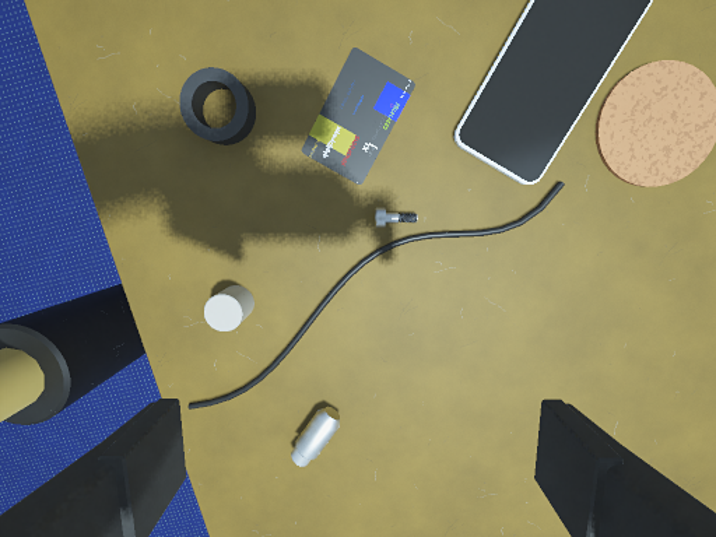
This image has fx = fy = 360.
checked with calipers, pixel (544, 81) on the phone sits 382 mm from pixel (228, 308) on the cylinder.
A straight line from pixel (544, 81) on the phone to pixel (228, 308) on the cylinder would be 382 mm long.
